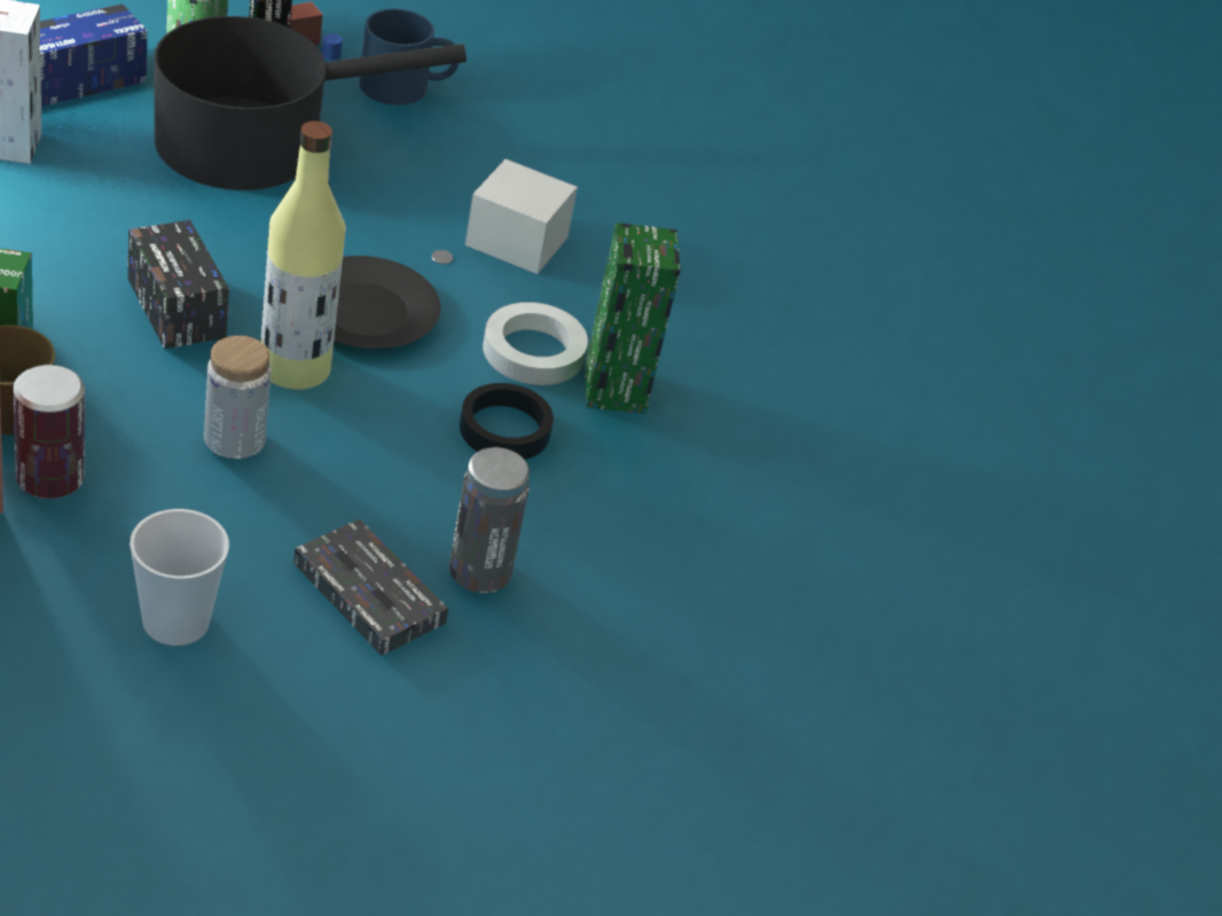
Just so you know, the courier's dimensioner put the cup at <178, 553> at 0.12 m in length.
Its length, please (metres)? 0.12
